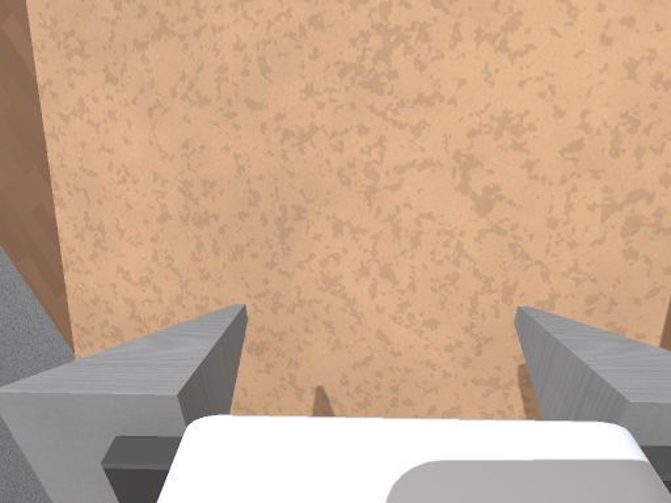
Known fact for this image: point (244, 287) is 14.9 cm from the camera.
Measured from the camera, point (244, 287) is 14.9 cm away.
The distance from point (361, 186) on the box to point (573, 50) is 6.5 cm.
